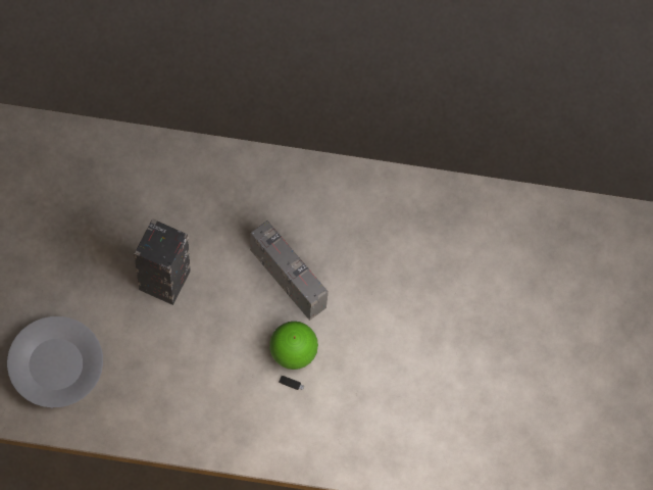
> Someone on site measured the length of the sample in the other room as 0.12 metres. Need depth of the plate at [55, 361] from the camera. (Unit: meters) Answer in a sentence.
It's about 3.55 metres away.
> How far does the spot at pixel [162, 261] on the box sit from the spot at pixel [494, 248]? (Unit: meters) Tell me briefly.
Roughly 0.61 metres in a straight line.
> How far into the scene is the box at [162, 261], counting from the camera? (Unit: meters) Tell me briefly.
Looks like 3.43 metres.
